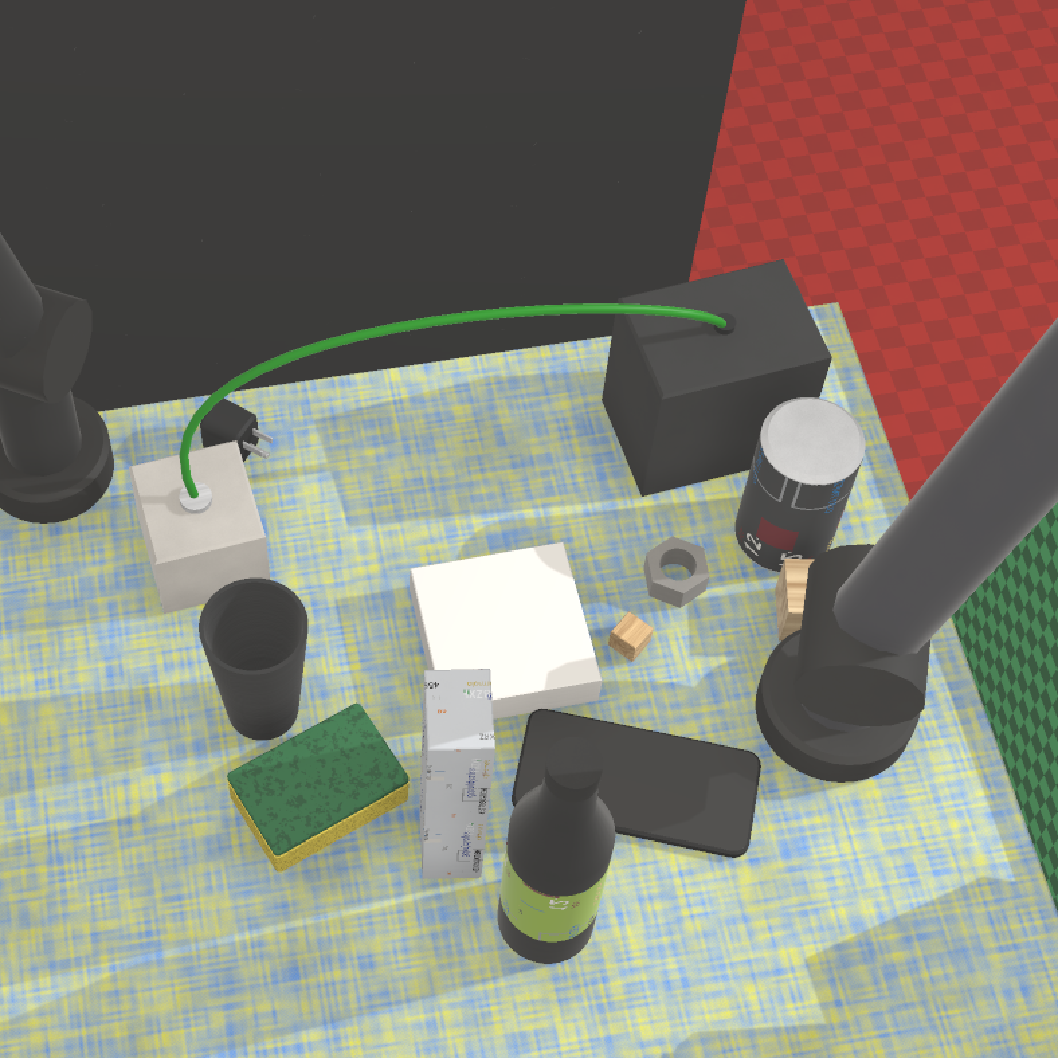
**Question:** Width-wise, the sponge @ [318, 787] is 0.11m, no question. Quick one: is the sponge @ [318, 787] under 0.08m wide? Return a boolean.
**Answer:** false

